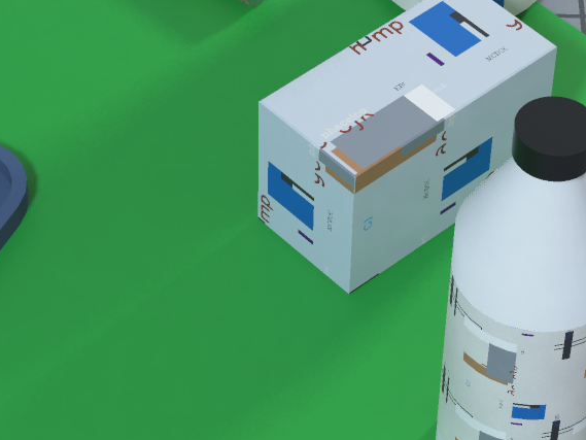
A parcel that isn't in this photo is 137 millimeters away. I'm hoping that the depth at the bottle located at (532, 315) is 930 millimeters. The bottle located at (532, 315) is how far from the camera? about 903 millimeters
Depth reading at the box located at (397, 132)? about 1029 millimeters
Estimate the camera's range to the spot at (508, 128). about 1078 millimeters
